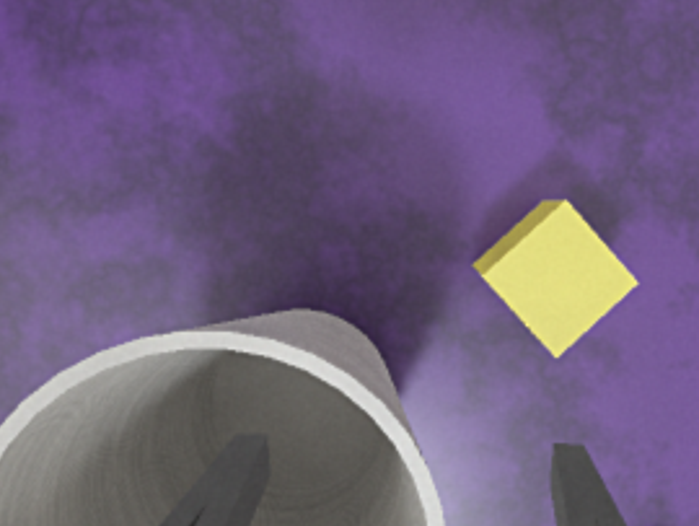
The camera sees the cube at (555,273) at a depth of 0.18m.
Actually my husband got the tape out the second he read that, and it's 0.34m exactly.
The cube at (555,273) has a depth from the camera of 0.34m.
